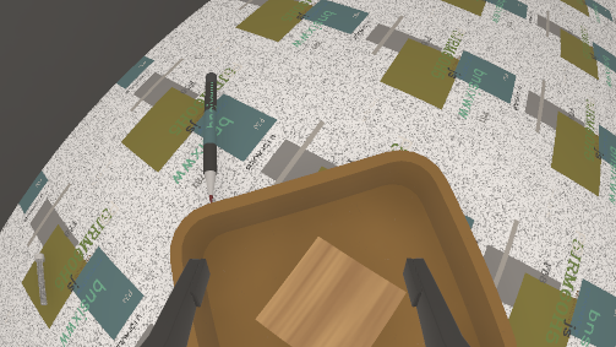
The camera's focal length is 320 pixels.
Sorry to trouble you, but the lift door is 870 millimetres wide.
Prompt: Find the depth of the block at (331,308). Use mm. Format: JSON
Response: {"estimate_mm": 131}

